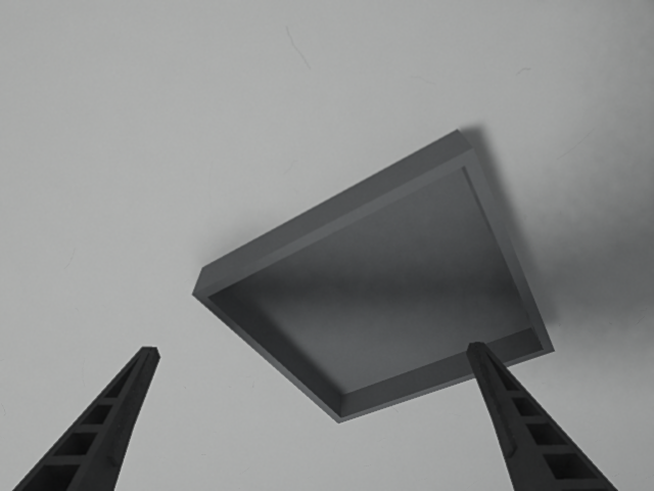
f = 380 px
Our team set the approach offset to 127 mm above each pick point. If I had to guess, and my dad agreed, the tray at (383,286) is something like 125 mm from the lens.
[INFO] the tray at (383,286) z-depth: 136 mm
